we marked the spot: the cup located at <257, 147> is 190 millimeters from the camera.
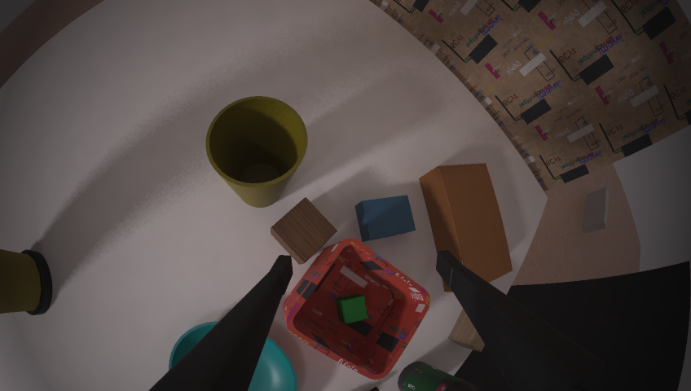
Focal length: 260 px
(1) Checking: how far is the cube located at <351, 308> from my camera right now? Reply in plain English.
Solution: Measured from the camera, the cube located at <351, 308> is 182 millimeters away.
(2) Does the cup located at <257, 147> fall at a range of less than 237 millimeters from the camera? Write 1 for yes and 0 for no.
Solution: 1
